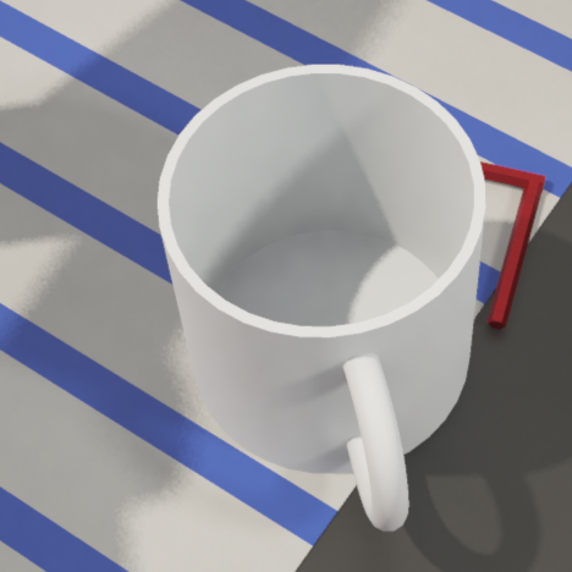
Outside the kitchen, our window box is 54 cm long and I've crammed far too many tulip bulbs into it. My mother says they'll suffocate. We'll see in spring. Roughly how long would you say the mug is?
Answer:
12.3 cm
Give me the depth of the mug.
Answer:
50 cm
